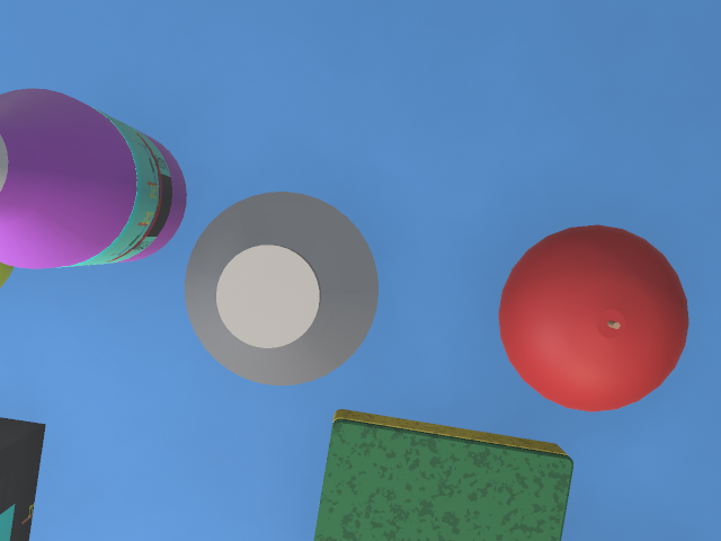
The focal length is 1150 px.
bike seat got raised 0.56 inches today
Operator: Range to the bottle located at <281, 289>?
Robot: 13 inches.
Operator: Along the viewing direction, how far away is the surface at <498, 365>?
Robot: 21 inches.
